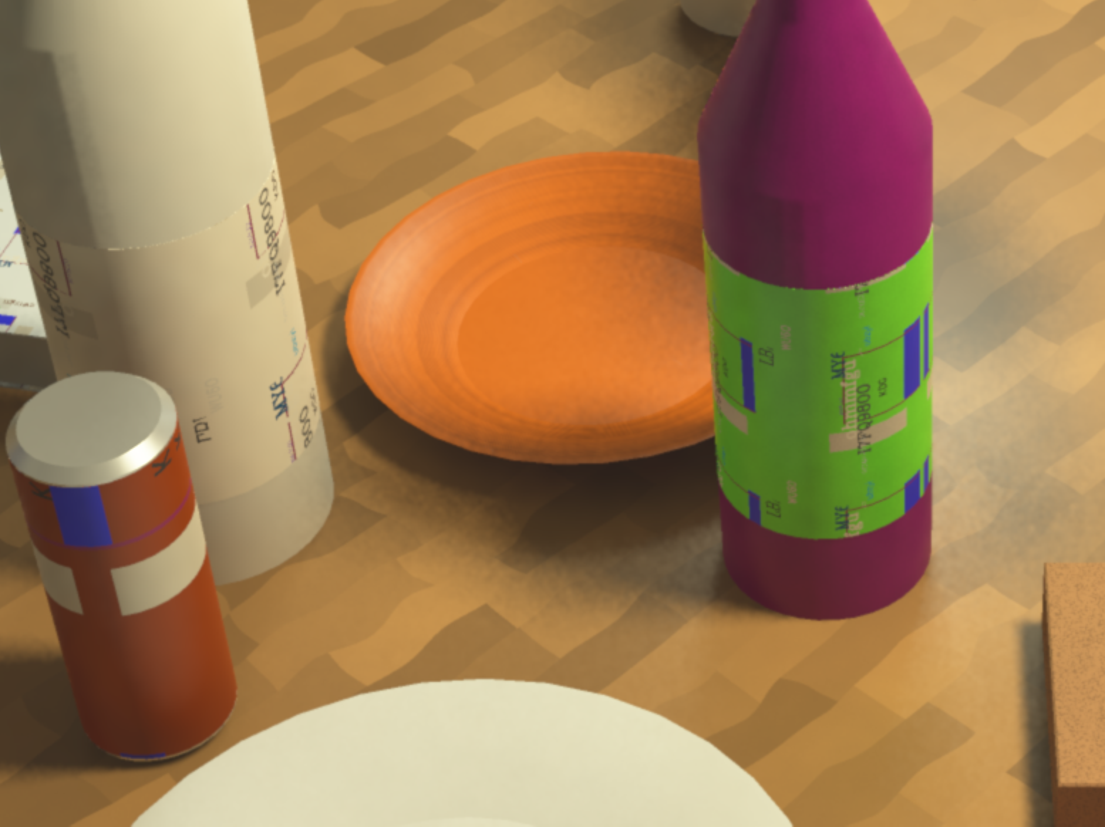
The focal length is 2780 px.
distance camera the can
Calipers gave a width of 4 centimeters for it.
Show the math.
Real size ≈ 4.0 cm (your figure)
Opposite edges: (44, 585), (204, 545)
Apparent size = √((204 − 44)² + (585 − 545)²) = 165 px
Distance = focal length × real size / apparent size = 2780 × 4.0 / 165 = 67.4 cm
